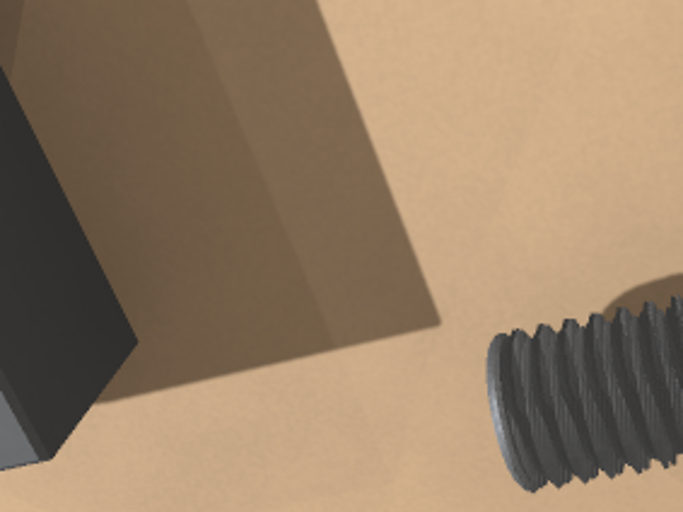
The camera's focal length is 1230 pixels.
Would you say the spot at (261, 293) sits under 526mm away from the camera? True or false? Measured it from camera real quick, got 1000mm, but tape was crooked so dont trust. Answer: true
